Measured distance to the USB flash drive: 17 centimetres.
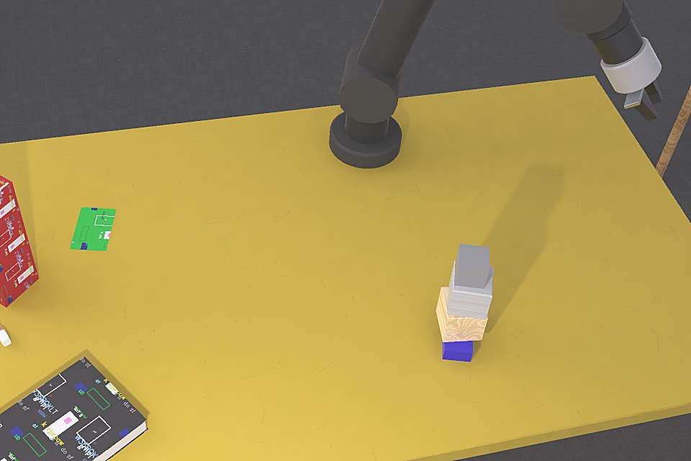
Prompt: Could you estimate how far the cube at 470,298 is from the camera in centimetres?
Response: ~125 centimetres

